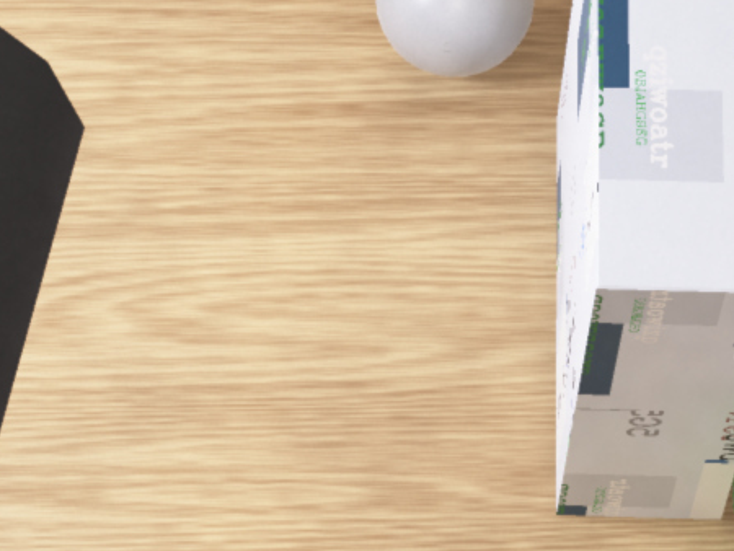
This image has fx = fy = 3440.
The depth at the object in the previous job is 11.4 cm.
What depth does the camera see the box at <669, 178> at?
101.7 cm
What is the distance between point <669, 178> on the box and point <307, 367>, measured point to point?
22.3 cm
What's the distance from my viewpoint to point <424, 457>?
118.8 cm
